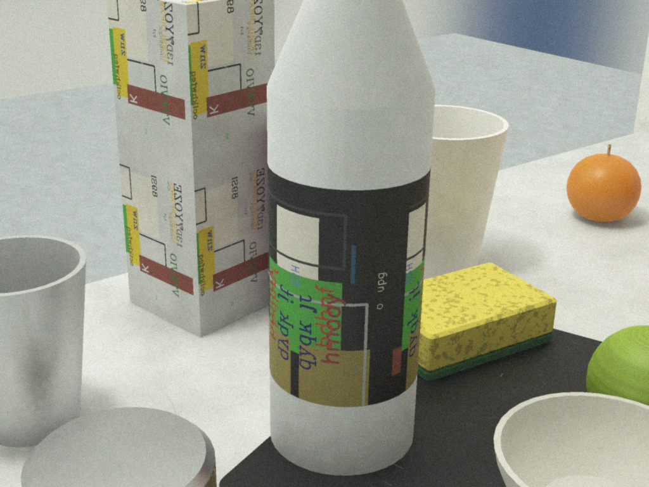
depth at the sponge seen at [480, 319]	54.2cm
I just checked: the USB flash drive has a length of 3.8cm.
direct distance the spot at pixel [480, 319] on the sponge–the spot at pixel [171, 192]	20cm
